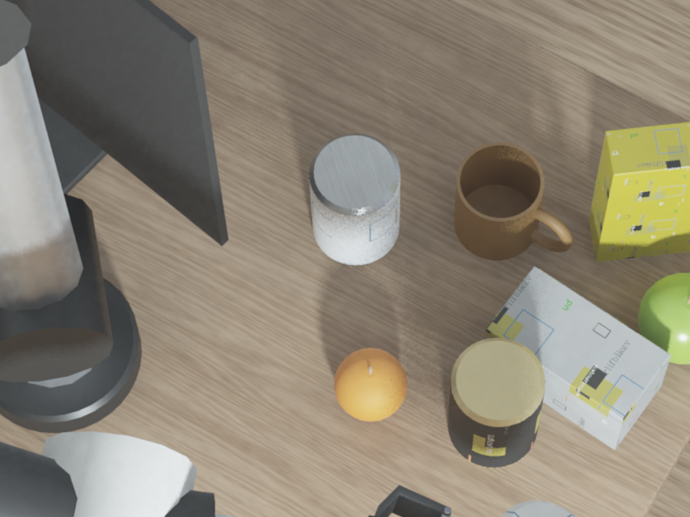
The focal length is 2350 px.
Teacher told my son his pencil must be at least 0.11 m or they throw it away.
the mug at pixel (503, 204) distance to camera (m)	2.01
